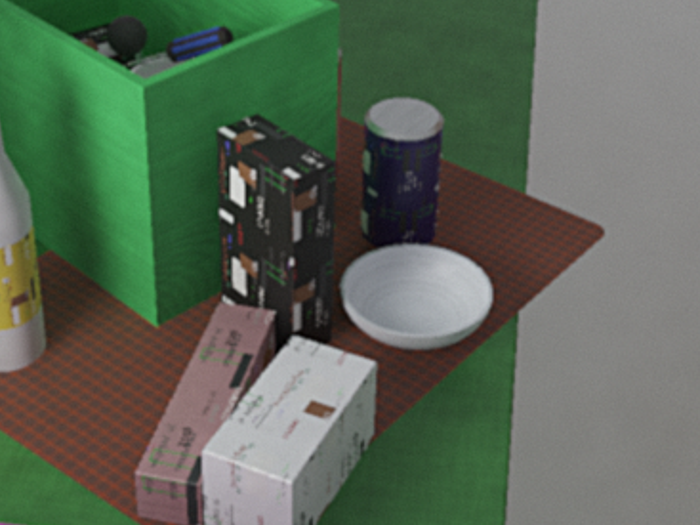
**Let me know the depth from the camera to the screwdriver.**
The screwdriver sits about 1143 mm away.

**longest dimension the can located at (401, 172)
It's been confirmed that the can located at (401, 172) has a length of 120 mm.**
120 mm.

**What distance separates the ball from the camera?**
The camera is 1176 mm from the ball.

